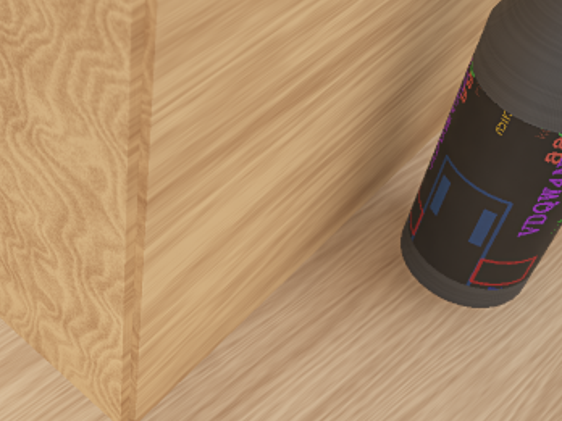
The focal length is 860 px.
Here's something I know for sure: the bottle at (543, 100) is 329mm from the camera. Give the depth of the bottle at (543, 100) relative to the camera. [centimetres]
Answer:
32.9 cm
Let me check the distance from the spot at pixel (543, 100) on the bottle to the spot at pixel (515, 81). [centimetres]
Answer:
1.2 cm
